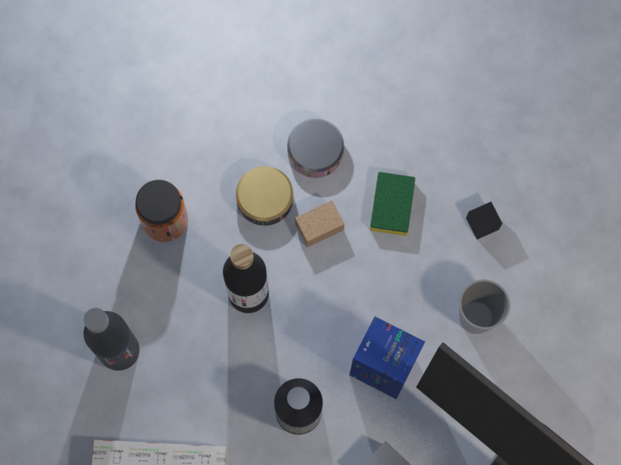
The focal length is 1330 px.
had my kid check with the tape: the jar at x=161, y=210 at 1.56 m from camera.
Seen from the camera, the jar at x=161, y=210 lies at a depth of 1.56 m.
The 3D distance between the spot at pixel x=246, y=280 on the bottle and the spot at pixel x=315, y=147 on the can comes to 0.24 m.
